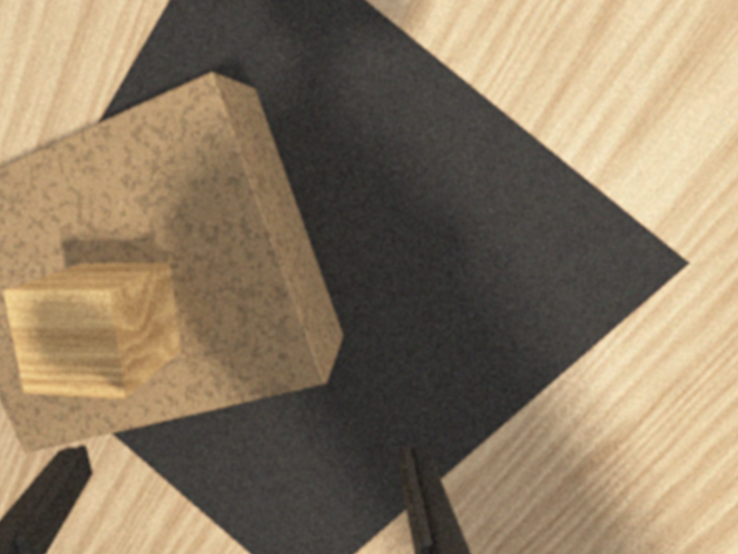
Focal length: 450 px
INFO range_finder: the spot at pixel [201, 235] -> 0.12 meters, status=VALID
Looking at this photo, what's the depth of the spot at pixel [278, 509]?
0.19 meters
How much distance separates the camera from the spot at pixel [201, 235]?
0.12 meters
